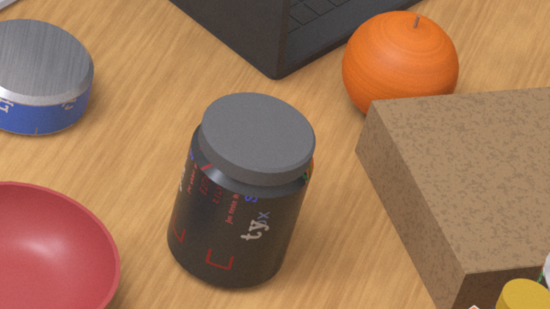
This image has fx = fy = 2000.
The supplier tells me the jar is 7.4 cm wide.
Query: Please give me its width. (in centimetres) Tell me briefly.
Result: 7.4 cm
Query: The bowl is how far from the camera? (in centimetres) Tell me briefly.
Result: The depth is 122.4 cm.
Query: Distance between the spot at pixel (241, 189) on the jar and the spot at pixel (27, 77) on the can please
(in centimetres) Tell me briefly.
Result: It comes to 19.2 cm.
